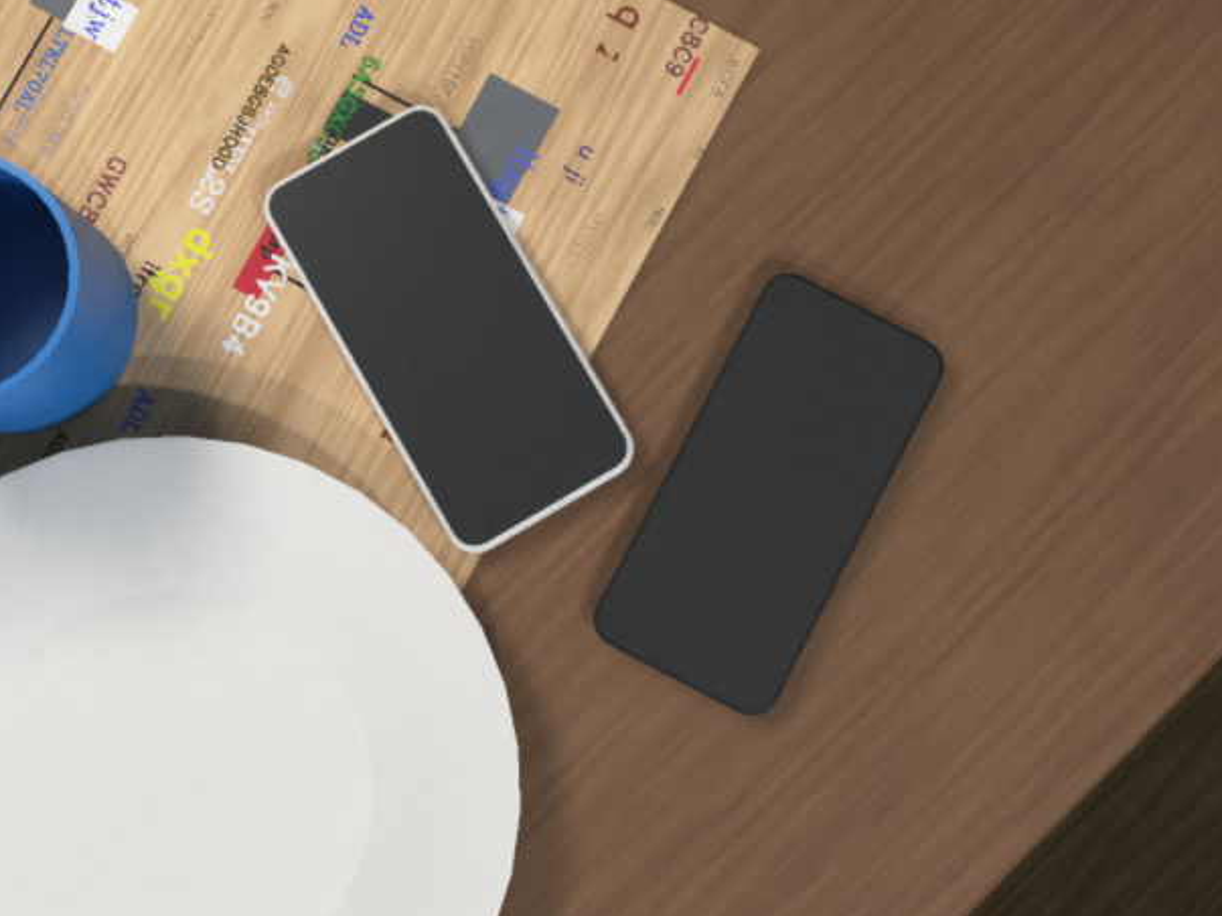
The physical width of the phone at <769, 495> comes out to 7.1 centimetres.
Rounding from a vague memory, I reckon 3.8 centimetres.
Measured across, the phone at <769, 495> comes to 7.1 centimetres.
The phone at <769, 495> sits 100.7 centimetres from the camera.
